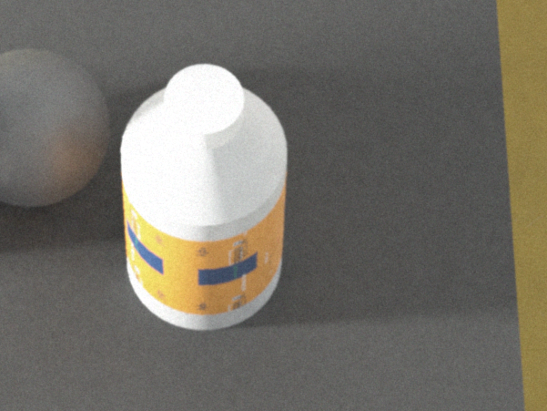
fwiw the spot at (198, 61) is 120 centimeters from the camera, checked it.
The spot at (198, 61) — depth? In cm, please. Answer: 120
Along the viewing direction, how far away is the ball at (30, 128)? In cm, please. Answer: 111.6
